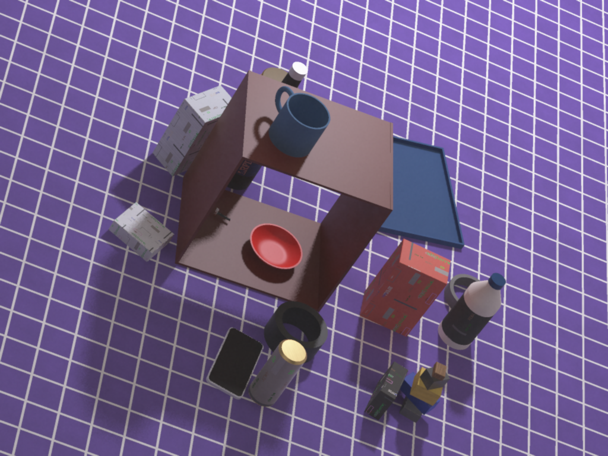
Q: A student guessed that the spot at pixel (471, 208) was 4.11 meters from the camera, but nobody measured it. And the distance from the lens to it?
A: 4.4 meters
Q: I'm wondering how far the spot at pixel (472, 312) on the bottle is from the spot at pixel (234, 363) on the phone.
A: 0.49 meters
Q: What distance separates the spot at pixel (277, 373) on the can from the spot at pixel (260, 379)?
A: 0.05 meters
